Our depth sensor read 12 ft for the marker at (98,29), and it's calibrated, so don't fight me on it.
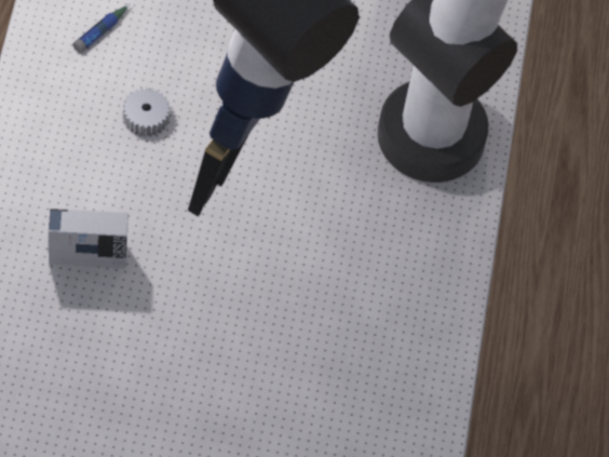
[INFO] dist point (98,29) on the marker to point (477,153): 2 ft
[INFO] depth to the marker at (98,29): 12 ft
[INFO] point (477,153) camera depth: 12 ft
